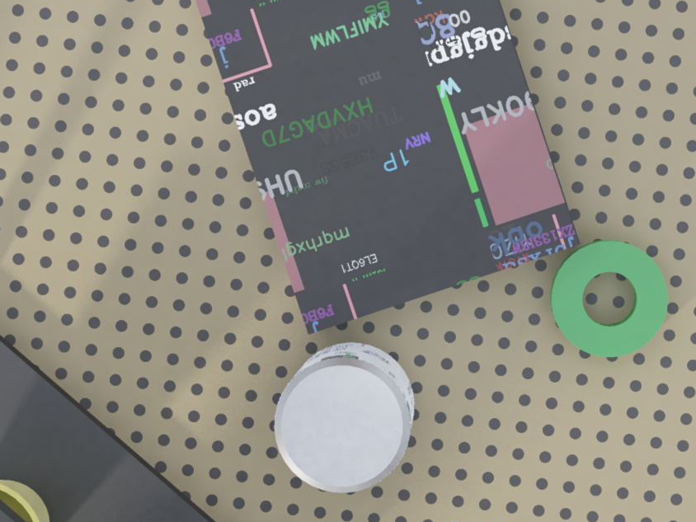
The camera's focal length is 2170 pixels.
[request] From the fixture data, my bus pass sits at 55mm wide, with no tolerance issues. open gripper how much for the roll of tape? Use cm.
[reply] ~6.9 cm.
